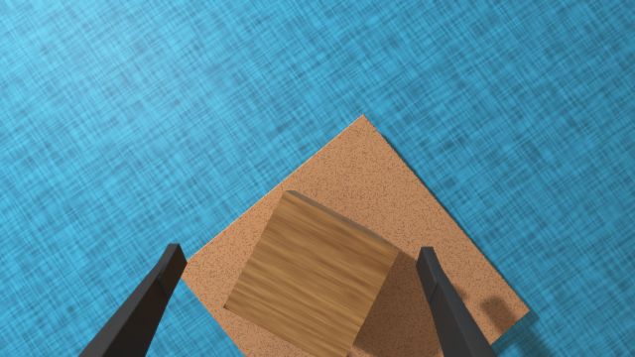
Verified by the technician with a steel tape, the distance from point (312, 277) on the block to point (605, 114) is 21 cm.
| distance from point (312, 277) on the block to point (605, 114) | 21 cm |
